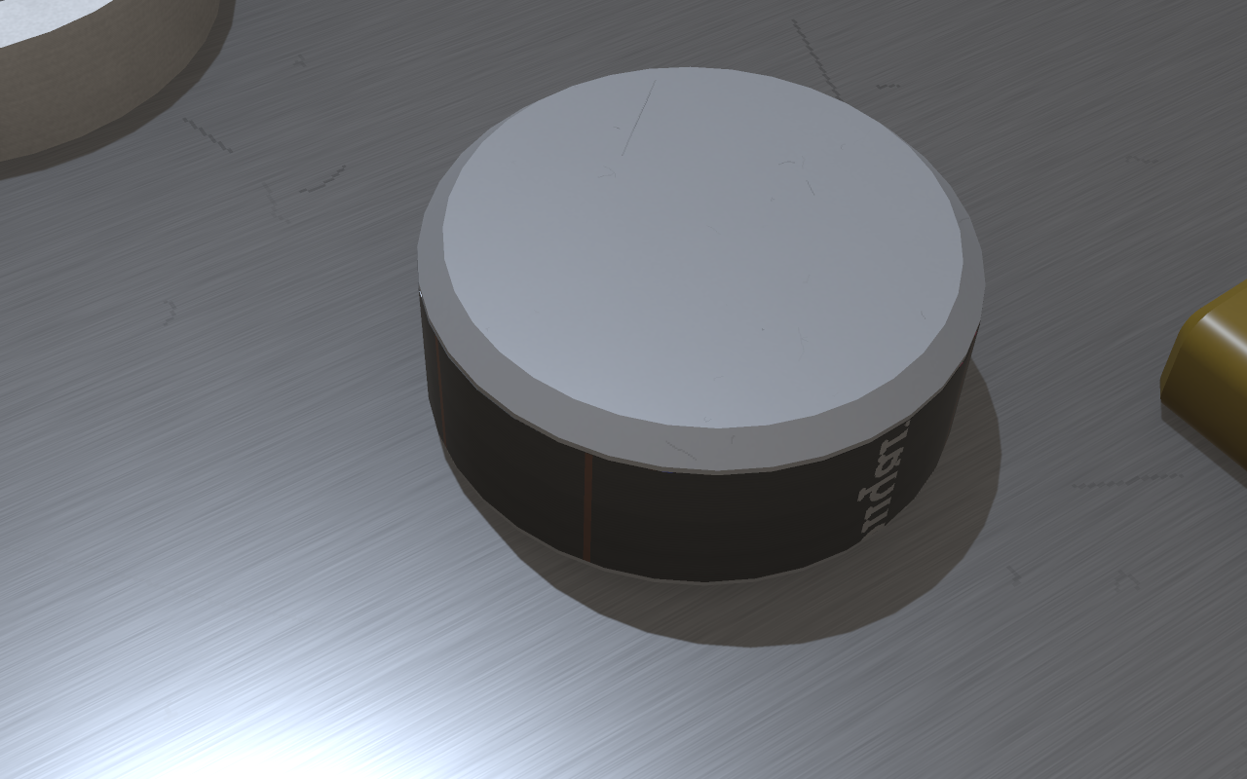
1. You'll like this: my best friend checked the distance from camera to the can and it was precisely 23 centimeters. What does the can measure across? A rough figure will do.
8 centimeters wide.
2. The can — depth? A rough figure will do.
Depth: 23 centimeters.
